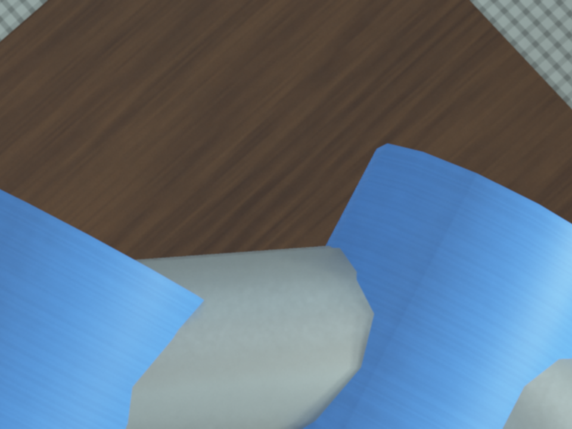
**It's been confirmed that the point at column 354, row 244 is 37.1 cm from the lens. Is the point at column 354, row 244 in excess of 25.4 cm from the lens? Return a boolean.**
True

